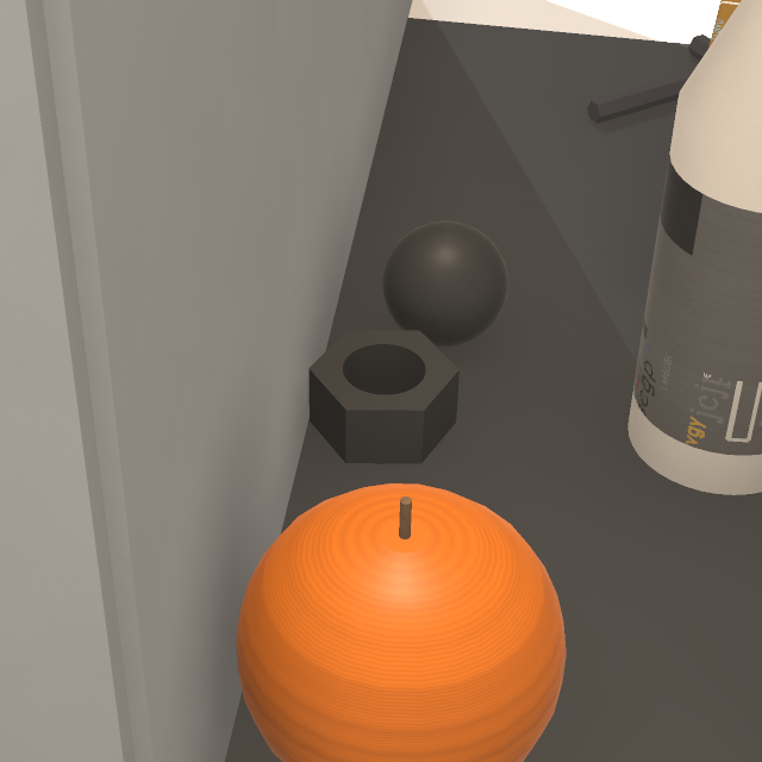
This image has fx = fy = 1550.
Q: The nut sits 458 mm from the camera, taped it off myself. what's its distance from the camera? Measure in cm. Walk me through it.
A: Distance ≈ 45.8 cm (from the question)
So the depth is 45.8 cm.
